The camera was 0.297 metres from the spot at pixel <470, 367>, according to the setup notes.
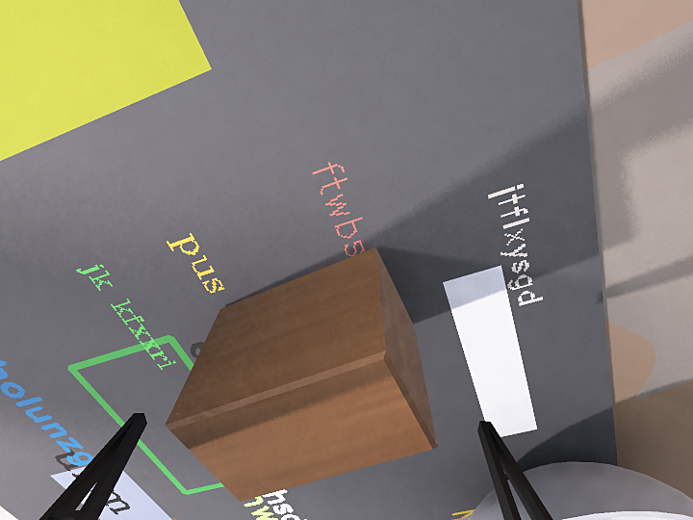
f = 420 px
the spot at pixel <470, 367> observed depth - 0.297 metres.
